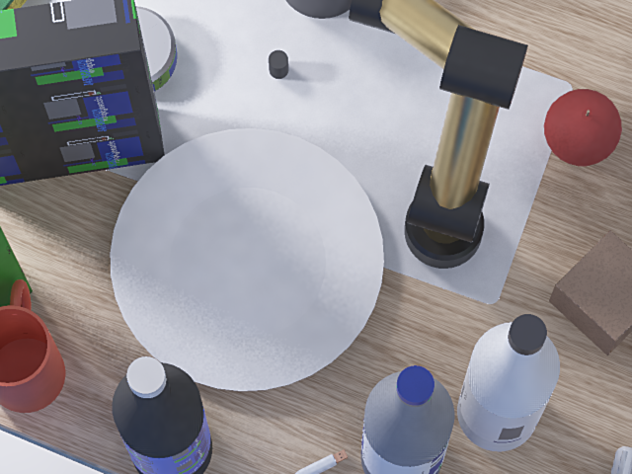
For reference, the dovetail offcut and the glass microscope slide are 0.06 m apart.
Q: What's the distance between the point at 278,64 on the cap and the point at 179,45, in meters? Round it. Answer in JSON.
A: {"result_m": 0.1}
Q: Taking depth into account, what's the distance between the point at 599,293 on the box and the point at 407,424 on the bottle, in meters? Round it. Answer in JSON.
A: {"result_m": 0.3}
